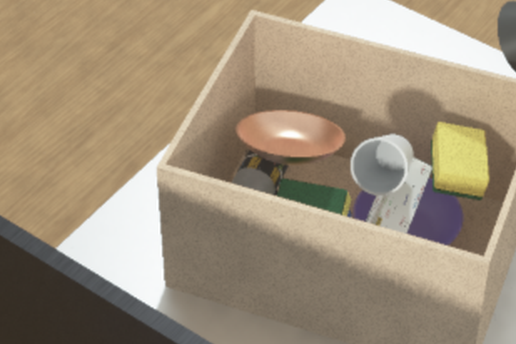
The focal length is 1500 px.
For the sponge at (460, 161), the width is 0.07 m.
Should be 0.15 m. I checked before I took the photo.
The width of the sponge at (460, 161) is 0.15 m.
